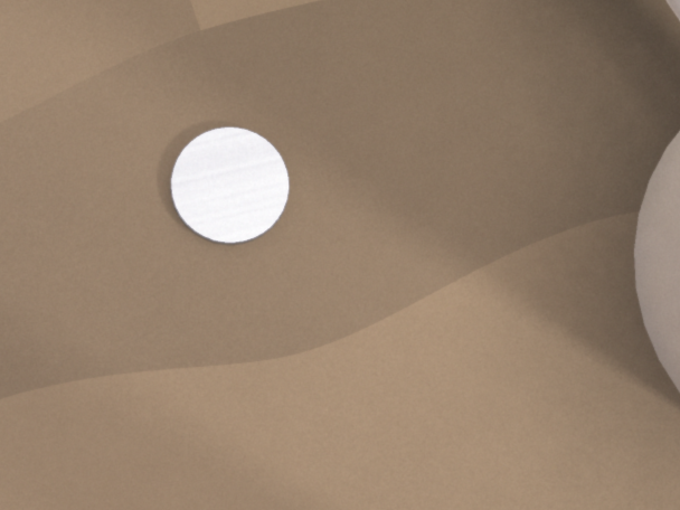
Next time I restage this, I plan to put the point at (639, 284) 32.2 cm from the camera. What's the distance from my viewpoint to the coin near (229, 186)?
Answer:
39.4 cm
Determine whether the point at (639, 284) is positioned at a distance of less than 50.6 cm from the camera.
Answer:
yes
